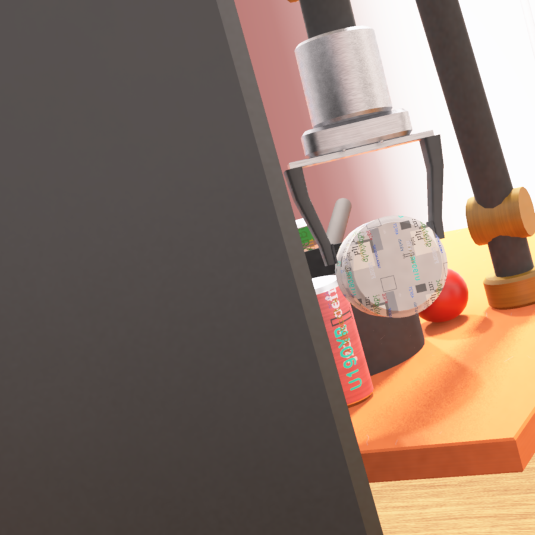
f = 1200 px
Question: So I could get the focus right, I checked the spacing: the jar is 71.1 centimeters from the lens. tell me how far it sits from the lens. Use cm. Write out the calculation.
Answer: Distance = 71.1 cm (as stated)
Answer: 71.1 cm
